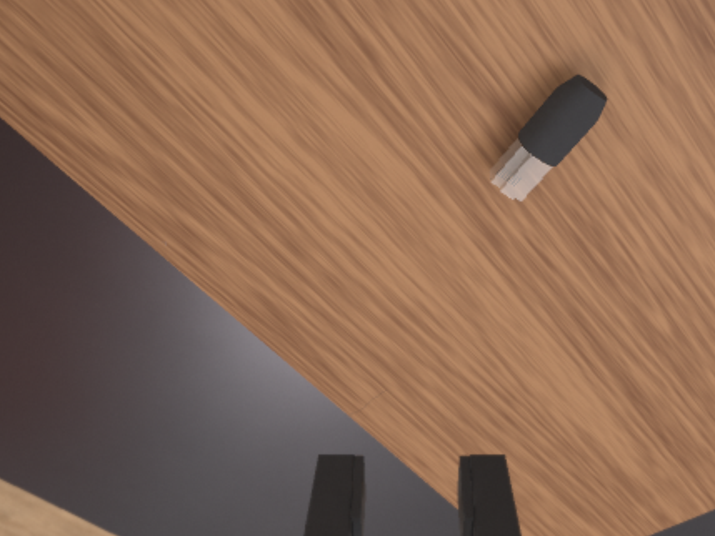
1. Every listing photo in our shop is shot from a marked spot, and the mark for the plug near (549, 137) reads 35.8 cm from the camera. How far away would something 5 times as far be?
179 cm.
